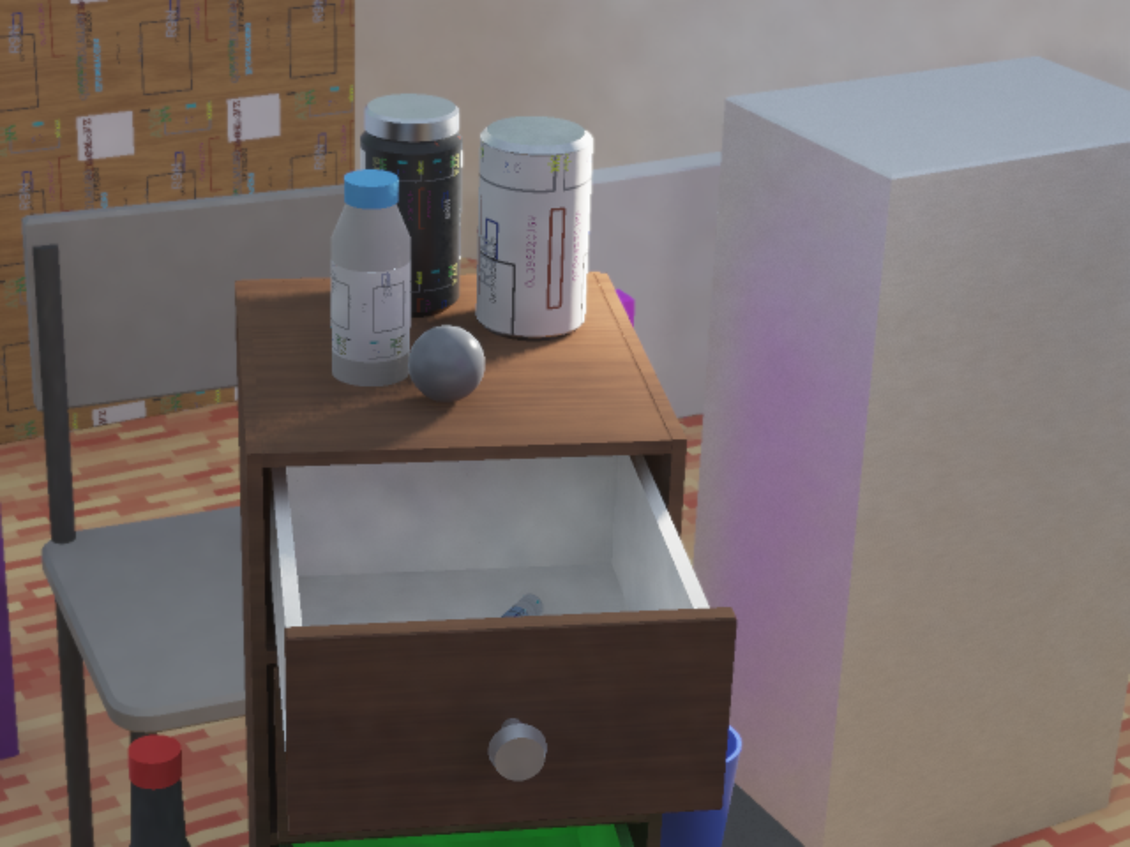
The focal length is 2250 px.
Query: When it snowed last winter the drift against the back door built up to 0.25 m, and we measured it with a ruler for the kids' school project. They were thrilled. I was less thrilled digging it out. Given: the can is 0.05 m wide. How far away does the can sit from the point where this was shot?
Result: 1.02 m.
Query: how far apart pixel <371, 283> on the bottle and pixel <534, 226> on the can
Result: 0.09 m.
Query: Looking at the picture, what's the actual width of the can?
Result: 0.05 m.
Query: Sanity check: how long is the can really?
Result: 0.1 m.
